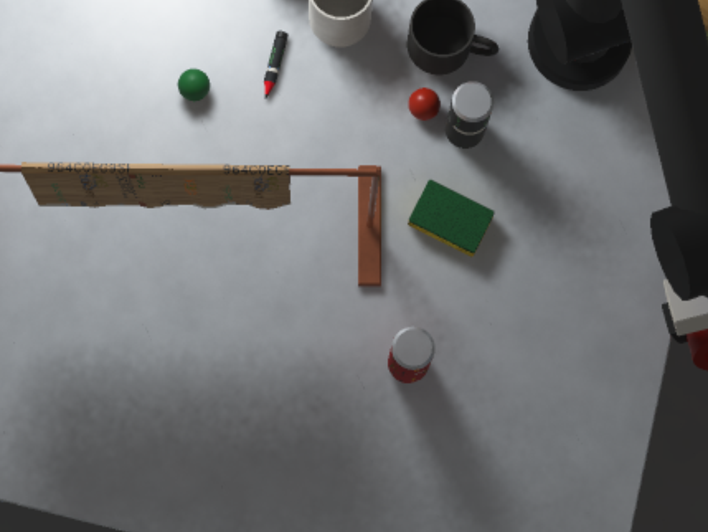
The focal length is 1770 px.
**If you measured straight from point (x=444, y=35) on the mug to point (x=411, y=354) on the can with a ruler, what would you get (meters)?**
roughly 0.47 meters

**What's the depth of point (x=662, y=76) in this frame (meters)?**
roughly 1.9 meters

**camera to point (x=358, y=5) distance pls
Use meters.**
roughly 2.37 meters

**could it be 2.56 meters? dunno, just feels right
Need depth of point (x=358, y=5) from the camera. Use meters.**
roughly 2.37 meters

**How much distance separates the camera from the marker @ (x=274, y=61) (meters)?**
roughly 2.34 meters

